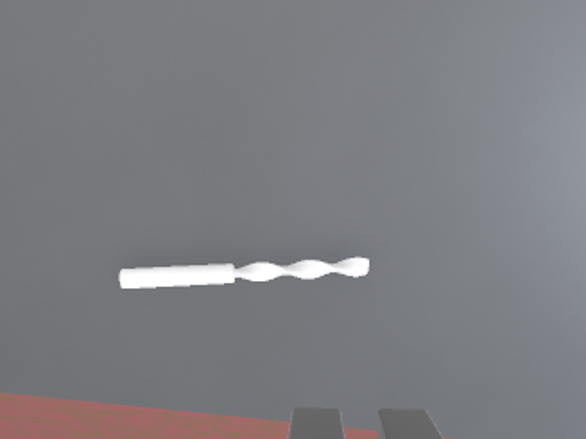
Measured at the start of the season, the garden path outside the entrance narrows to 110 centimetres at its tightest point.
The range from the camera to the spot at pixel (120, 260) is 15.7 centimetres.
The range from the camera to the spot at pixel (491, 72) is 14.4 centimetres.
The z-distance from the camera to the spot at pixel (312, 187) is 15.3 centimetres.
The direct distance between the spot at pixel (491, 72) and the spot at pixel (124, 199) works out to 9.7 centimetres.
